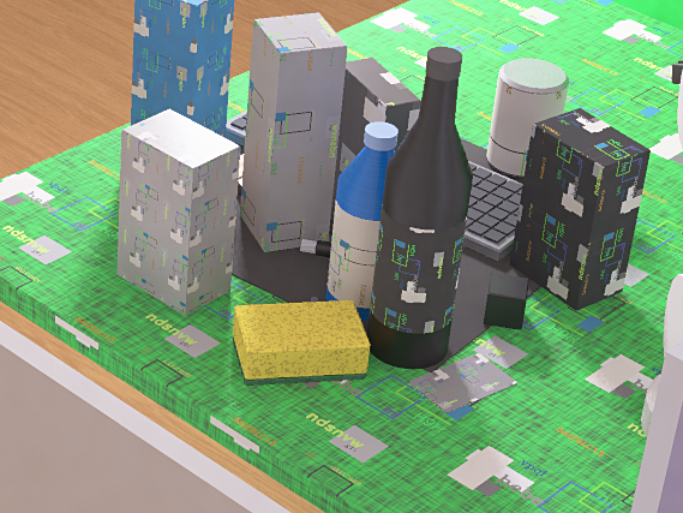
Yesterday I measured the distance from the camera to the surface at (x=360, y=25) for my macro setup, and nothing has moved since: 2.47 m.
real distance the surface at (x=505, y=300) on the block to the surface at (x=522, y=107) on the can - 0.3 m.
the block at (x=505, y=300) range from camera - 1.92 m.
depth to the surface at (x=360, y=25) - 2.47 m.
